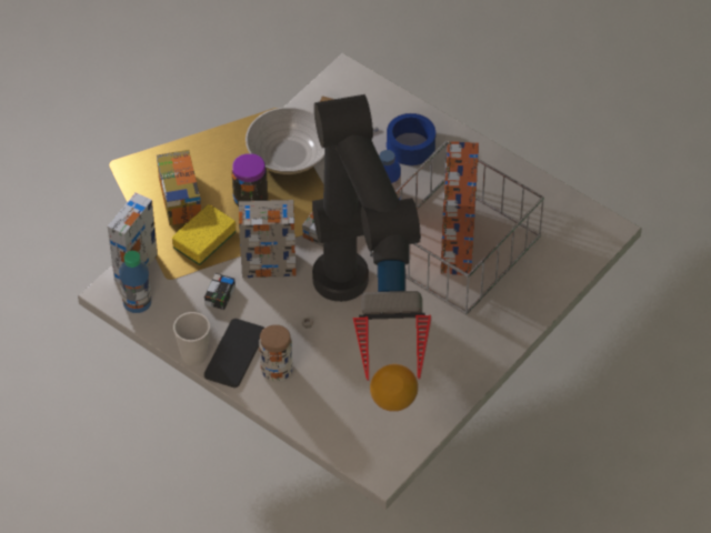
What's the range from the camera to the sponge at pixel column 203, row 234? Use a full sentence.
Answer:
The depth of the sponge at pixel column 203, row 234 is 4.8 m.
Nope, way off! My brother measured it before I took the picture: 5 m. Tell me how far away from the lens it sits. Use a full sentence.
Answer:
Measured from the camera, the sponge at pixel column 203, row 234 is 5 m away.
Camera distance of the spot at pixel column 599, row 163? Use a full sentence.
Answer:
The spot at pixel column 599, row 163 is at a depth of 6.1 m.
